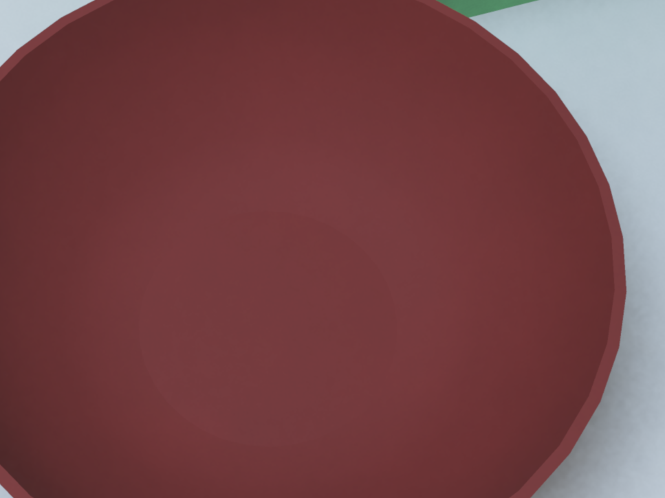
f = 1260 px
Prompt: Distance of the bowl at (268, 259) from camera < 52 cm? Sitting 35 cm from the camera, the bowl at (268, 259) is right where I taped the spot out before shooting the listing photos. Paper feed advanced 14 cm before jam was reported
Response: yep

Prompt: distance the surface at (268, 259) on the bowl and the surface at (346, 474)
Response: 7 cm

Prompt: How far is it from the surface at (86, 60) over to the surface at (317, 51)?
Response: 6 cm

